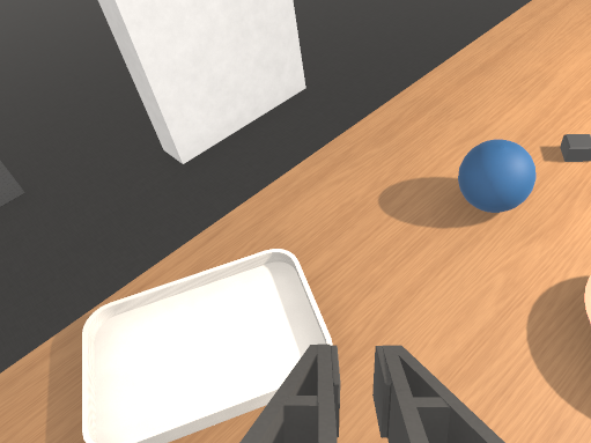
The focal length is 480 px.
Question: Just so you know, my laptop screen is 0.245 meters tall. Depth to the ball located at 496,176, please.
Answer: approximately 0.344 meters

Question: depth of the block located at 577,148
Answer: approximately 0.397 meters

